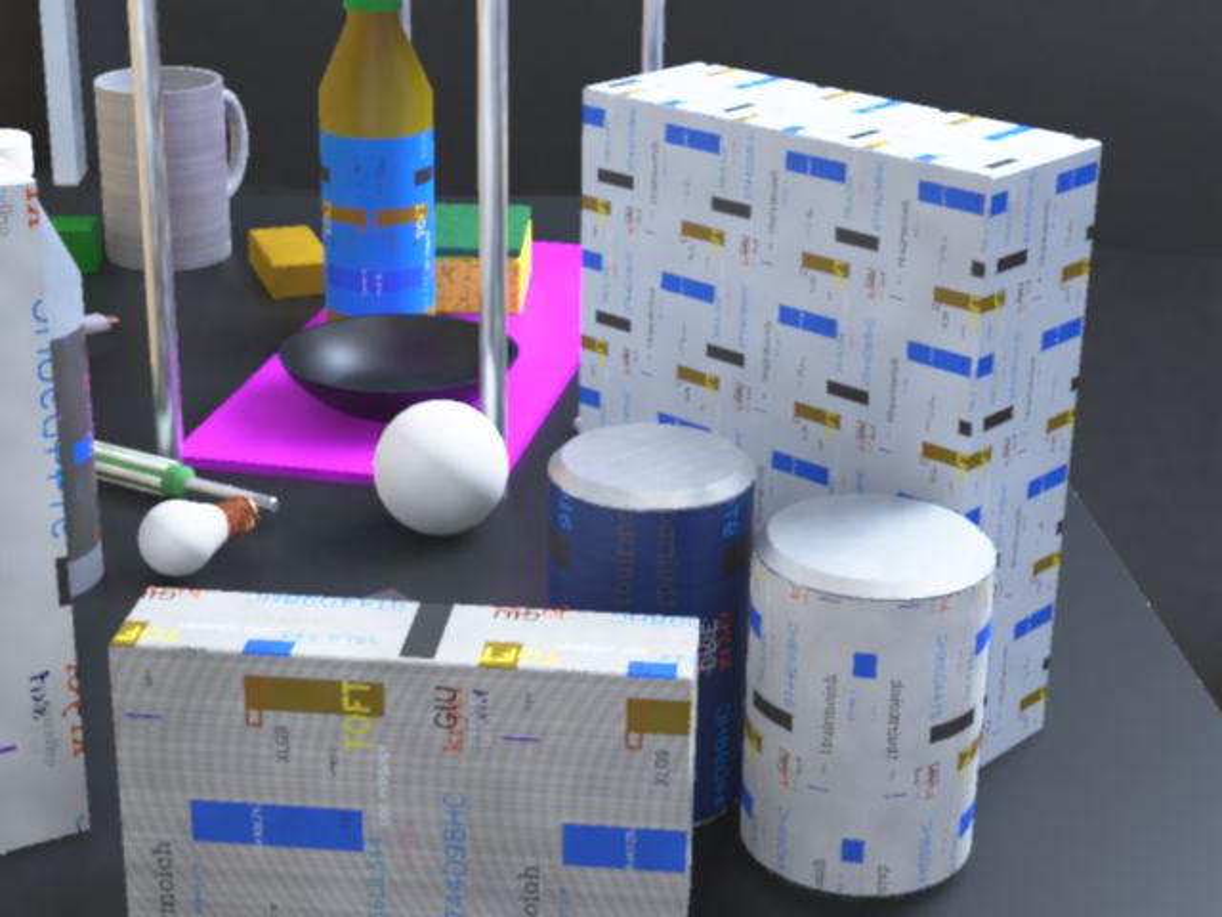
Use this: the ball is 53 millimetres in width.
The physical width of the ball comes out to 53 millimetres.
